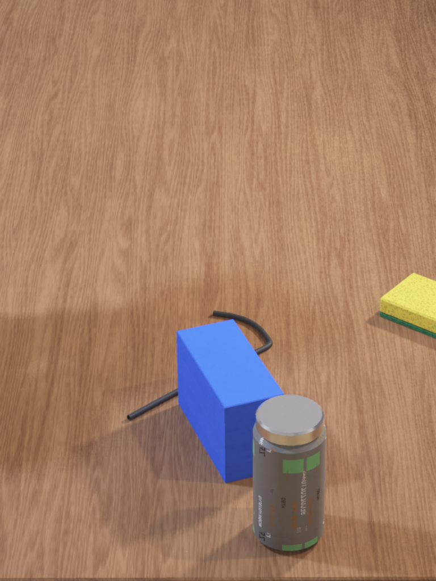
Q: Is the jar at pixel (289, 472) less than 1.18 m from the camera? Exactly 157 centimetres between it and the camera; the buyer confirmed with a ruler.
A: no
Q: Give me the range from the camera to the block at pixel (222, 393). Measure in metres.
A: The depth is 1.68 m.
